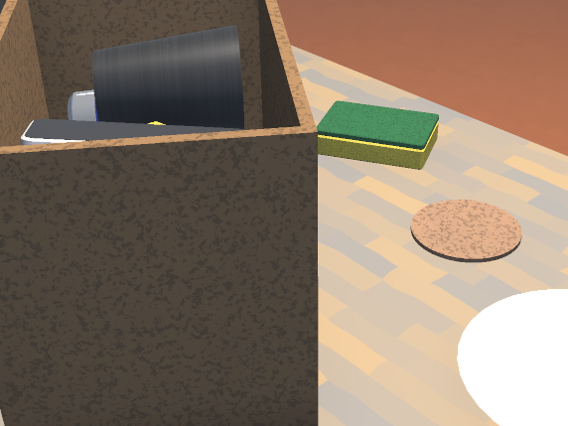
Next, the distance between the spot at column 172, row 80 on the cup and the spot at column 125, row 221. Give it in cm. 15.6 centimetres
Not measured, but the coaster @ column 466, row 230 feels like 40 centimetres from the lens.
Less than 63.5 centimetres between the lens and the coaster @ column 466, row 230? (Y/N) N
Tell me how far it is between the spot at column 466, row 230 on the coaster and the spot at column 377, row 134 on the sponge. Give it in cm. 15.7 centimetres
